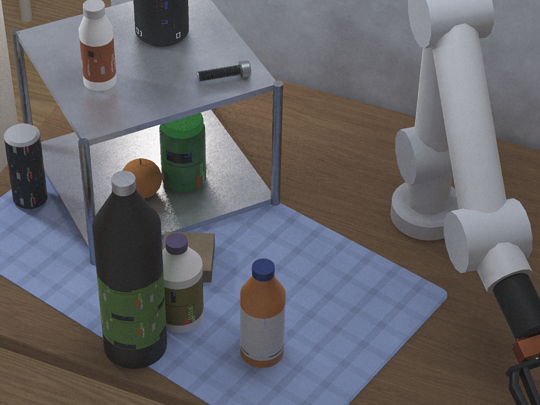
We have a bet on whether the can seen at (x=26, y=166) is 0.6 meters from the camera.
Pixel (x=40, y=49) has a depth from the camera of 2.1 meters.
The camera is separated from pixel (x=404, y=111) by 2.39 meters.
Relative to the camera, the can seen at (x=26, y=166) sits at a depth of 2.13 meters.
